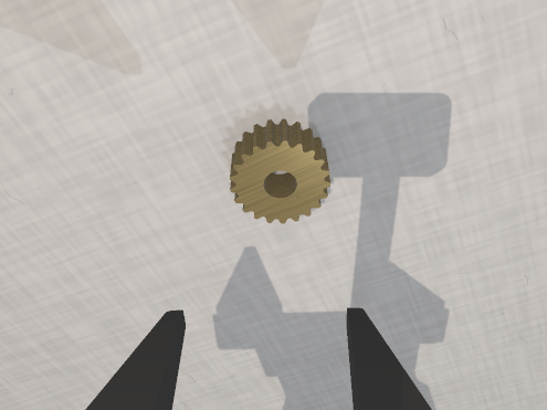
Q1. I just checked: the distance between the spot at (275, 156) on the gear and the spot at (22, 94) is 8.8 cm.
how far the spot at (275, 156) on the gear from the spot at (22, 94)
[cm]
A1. 8.8 cm

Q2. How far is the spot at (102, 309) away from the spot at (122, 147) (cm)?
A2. 8.8 cm

